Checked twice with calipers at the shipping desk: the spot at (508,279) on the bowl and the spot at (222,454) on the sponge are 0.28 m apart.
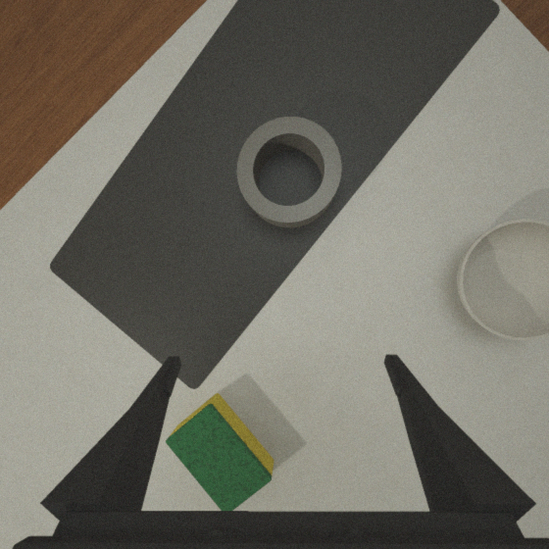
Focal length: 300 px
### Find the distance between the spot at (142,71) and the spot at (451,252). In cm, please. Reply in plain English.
I get 31.8 centimeters.

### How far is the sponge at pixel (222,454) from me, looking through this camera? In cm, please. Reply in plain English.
That's 25.4 centimeters.

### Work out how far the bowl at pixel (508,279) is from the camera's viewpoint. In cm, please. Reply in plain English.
24.9 centimeters from the camera.

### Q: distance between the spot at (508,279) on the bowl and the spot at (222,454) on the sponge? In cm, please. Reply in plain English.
I get 28 centimeters.

